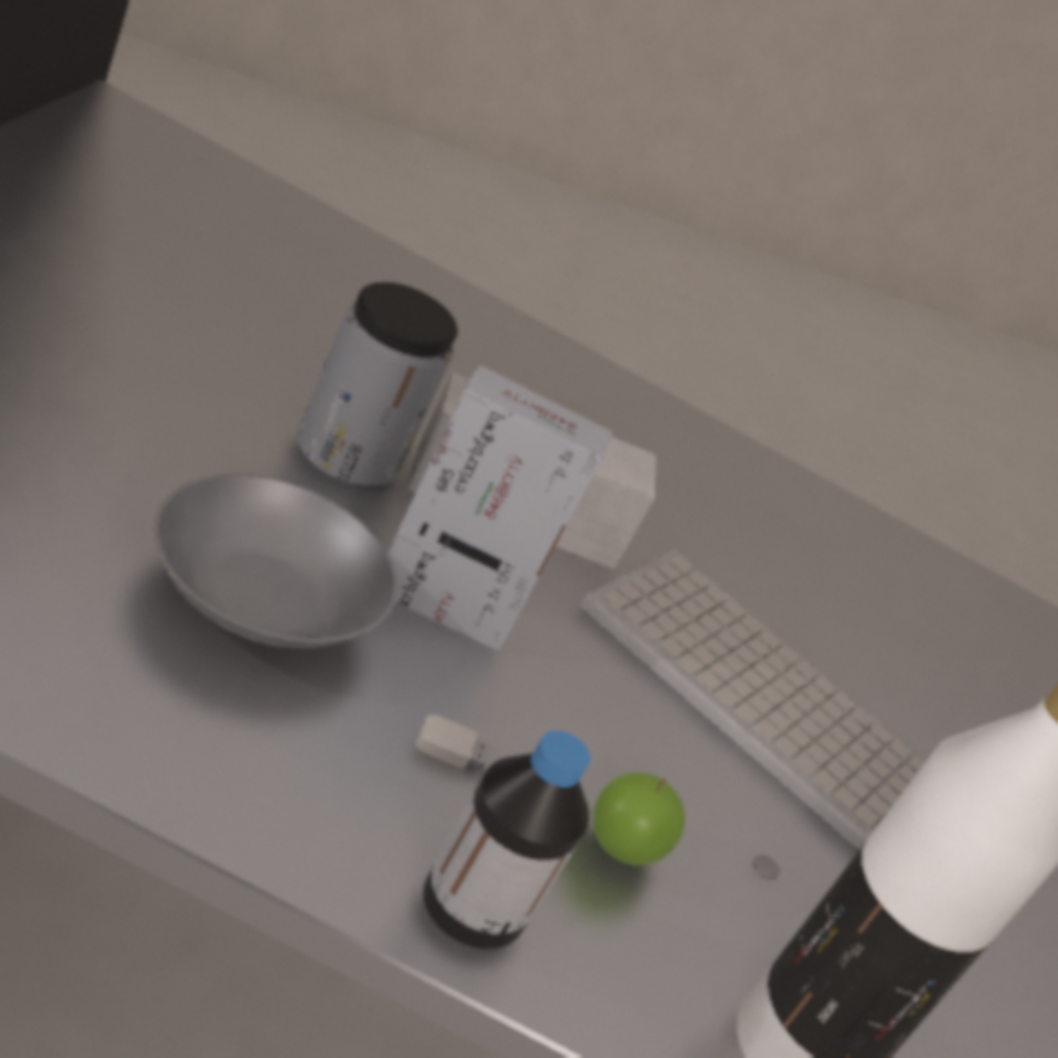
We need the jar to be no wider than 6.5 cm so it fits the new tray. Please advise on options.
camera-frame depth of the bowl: 113 cm.
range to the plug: 105.9 cm.
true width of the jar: 7.9 cm.
